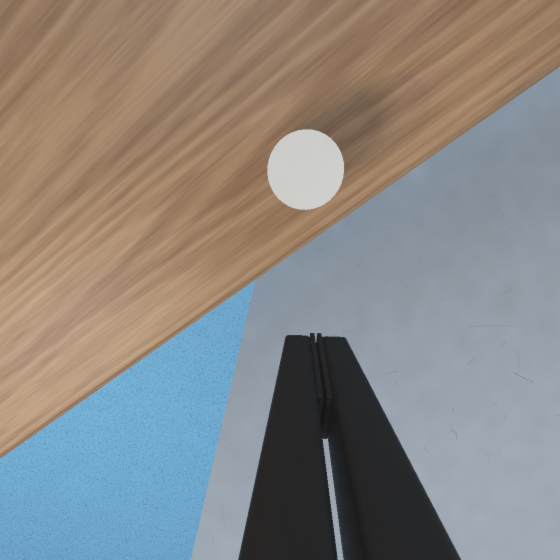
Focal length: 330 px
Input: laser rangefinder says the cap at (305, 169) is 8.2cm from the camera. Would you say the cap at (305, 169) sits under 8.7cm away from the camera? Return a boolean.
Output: True
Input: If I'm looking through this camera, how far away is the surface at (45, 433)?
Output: Approximately 161.9cm
